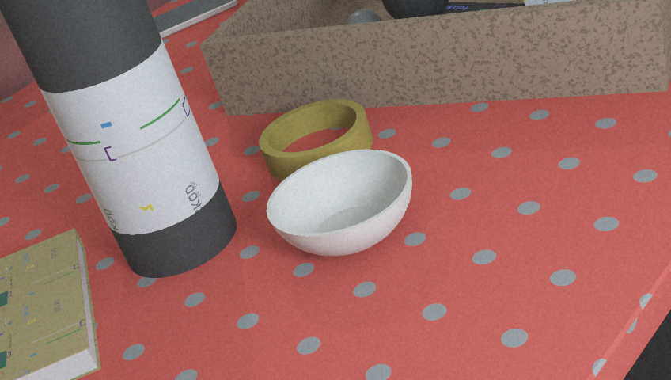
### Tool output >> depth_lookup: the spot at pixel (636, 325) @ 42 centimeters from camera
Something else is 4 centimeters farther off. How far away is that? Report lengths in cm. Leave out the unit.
46

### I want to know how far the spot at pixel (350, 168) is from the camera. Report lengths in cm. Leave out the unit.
56.2

